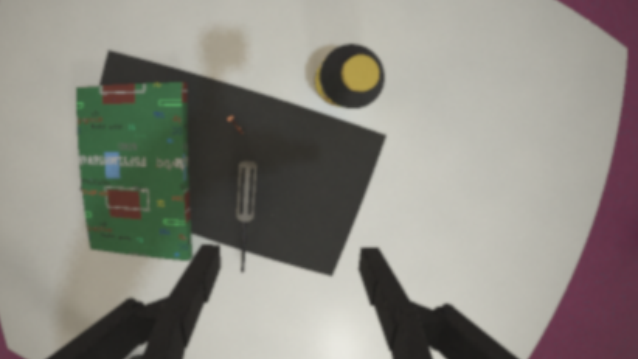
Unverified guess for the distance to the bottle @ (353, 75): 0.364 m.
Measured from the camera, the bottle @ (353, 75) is 0.271 m away.
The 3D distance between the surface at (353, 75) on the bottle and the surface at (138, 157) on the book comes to 0.287 m.
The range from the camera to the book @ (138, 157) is 0.387 m.
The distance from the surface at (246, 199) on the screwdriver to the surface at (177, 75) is 0.178 m.
